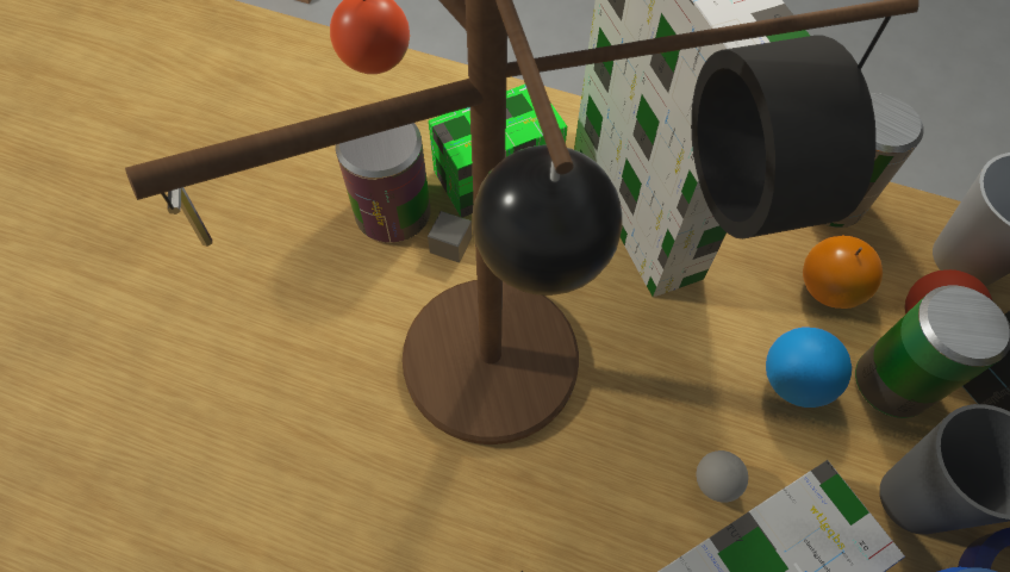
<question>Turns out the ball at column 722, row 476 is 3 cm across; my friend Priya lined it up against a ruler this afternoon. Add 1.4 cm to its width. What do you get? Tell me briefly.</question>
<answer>Going by the figure you gave, it's 4.4 cm.</answer>
